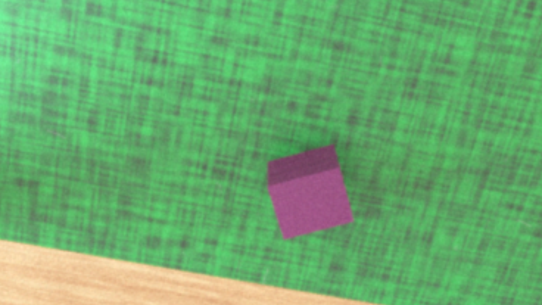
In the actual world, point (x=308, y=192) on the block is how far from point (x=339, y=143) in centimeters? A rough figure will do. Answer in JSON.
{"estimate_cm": 5}
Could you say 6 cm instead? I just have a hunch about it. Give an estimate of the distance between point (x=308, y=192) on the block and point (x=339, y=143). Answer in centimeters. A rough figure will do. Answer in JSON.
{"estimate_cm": 5}
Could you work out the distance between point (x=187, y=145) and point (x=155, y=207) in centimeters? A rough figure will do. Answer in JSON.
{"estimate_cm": 5}
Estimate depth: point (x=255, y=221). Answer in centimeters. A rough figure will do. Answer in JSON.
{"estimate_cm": 46}
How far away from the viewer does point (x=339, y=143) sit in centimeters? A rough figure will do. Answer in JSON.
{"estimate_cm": 44}
